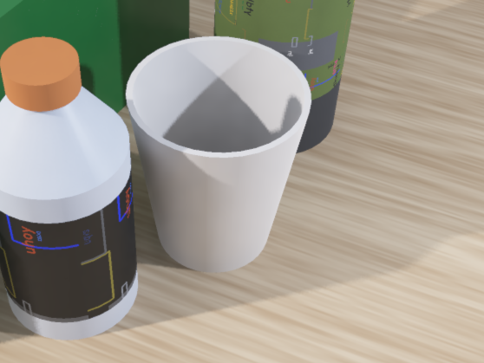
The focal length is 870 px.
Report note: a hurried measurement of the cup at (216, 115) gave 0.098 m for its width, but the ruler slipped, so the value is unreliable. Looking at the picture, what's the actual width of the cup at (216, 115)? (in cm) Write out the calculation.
Depth ≈ 40.0 cm
Endpoints: (143, 170), (302, 132)
Apparent span = √((302 - 143)² + (170 - 132)²) = 163 px
Actual span = depth · apparent span / focal length = 40.0 · 163 / 870 = 7.5 cm
